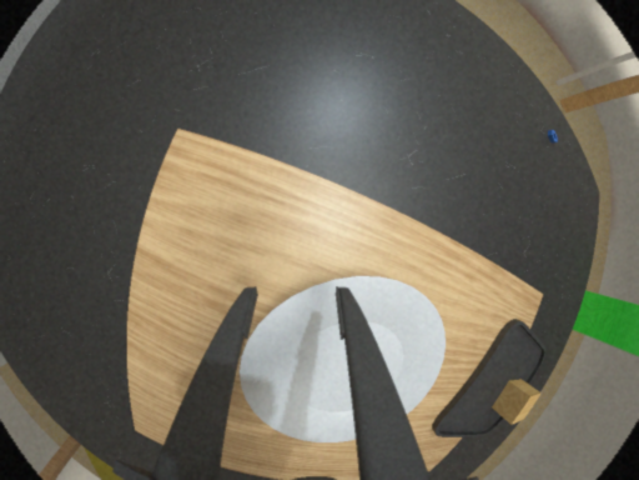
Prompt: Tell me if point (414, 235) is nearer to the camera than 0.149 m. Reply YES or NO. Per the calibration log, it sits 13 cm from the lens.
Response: YES

